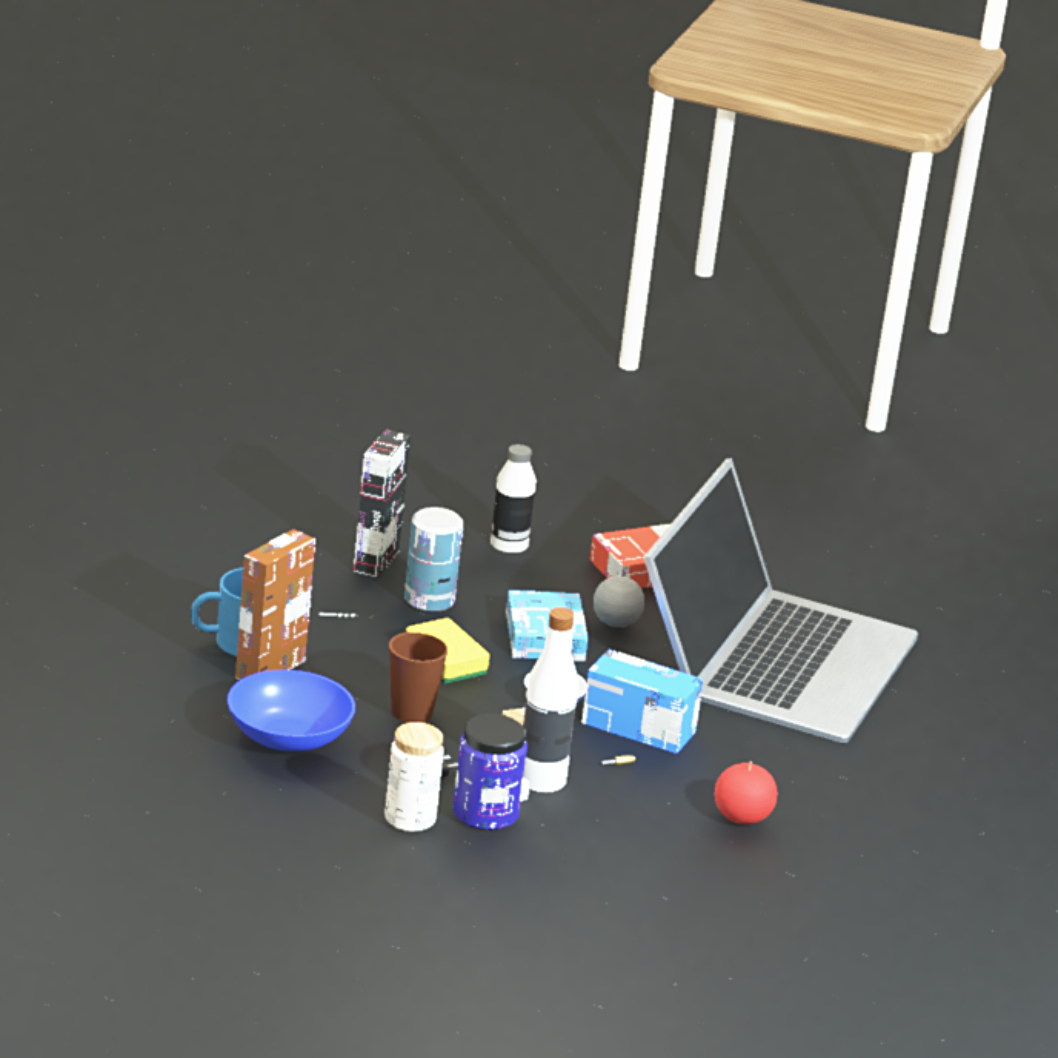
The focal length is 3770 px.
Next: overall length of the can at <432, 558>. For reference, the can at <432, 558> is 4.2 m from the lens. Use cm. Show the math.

Distance ≈ 420.0 cm (your figure)
Edges: (428, 611), (438, 508)
Apparent size = √((438 - 428)² + (611 - 508)²) = 103 px
Actual size = distance × apparent size / focal length = 420.0 × 103 / 3770 = 11.5 cm
